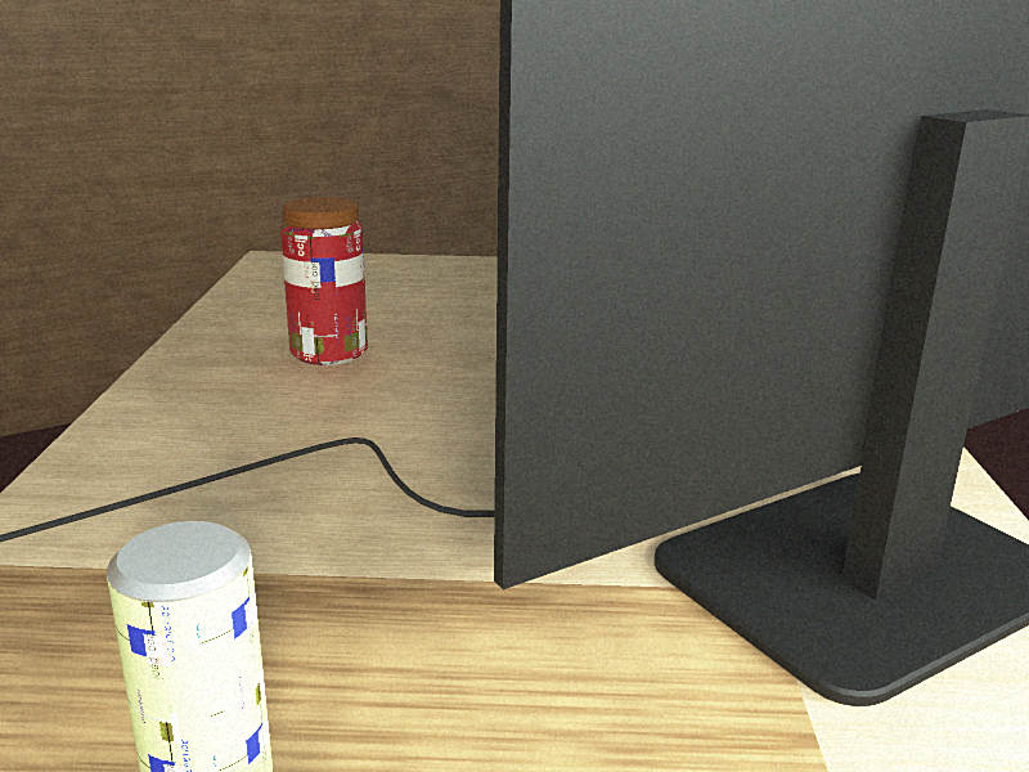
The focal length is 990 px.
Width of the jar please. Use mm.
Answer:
I'd say 71 mm.
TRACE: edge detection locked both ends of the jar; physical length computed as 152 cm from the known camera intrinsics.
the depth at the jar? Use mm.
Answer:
Looks like 882 mm.
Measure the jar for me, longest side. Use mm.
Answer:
I think there's been a mix-up: it looks like 152 mm, not 152 cm.
